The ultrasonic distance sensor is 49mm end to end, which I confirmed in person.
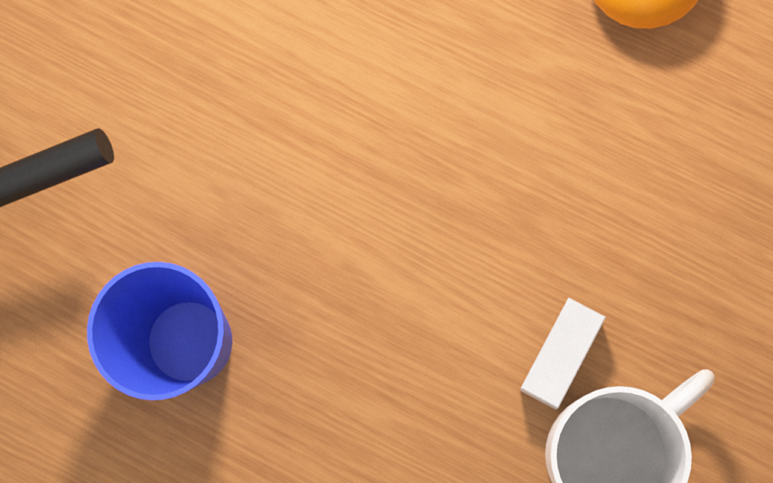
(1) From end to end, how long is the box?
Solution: ~63mm
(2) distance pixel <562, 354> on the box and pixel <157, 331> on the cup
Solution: ~259mm
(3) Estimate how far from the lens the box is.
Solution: ~932mm
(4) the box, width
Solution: ~25mm
